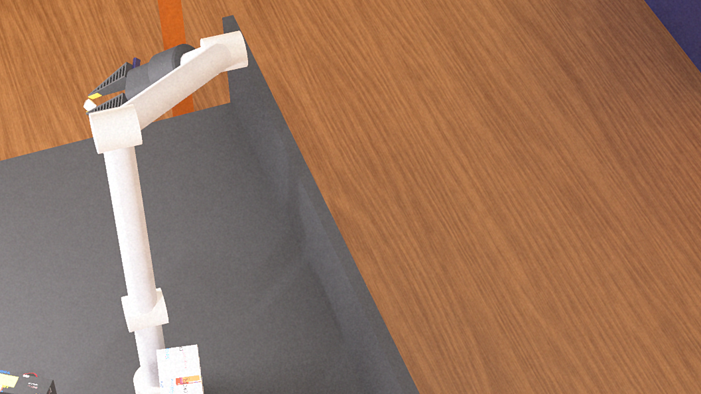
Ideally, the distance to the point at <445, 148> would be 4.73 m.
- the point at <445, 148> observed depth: 3.71 m
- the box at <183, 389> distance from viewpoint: 2.3 m
